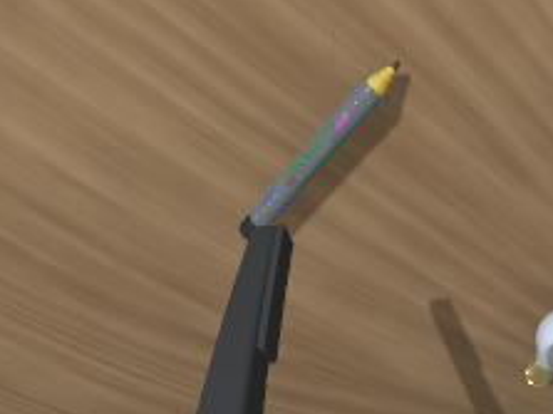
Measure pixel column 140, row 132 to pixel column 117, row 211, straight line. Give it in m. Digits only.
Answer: 0.04
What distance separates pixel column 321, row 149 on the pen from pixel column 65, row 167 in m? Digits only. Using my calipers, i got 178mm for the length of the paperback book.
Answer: 0.1
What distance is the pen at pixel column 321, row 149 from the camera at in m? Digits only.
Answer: 0.189
